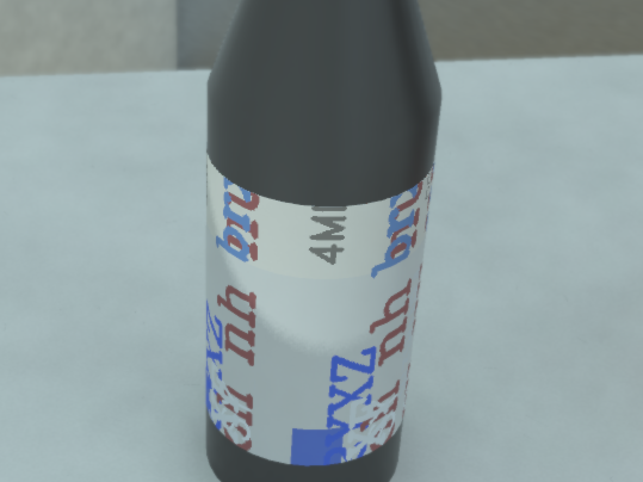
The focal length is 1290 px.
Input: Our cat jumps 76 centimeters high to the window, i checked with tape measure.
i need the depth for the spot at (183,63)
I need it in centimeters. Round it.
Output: 392
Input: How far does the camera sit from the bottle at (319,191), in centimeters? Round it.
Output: 24
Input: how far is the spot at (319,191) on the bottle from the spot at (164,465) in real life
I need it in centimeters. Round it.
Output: 9
